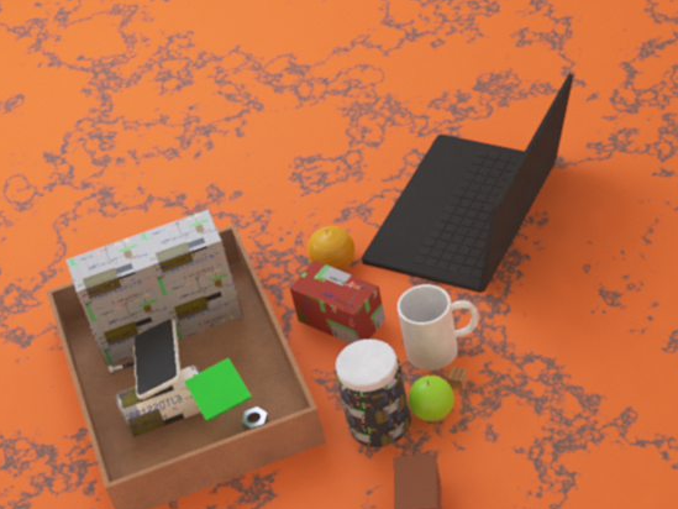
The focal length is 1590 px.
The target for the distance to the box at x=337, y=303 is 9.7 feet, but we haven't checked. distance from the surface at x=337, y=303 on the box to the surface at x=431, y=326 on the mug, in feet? 0.5 feet
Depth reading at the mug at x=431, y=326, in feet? 7.2 feet
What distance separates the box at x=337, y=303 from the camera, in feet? 7.5 feet
